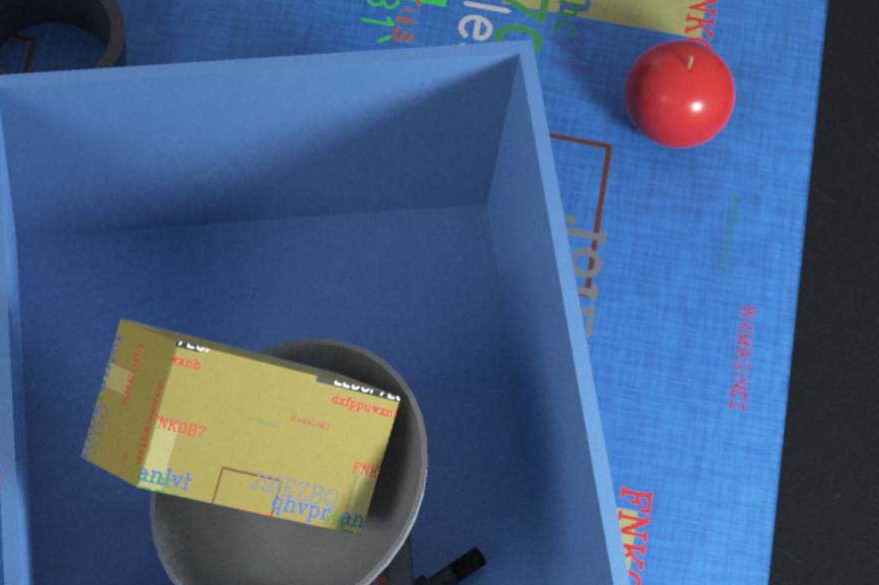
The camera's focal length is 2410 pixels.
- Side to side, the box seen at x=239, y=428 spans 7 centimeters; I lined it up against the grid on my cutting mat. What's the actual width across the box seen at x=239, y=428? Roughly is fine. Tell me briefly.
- 7 centimeters wide.
